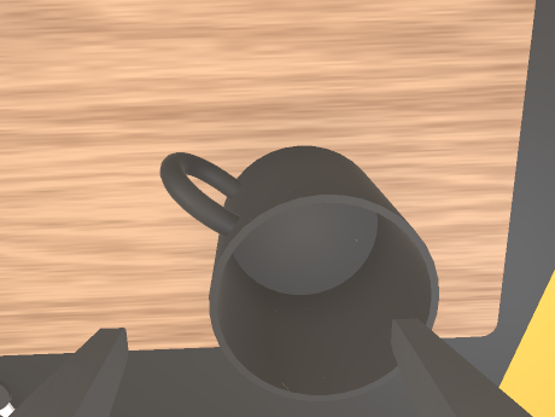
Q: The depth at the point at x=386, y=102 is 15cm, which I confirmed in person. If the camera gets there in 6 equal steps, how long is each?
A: That comes to 2.5cm.
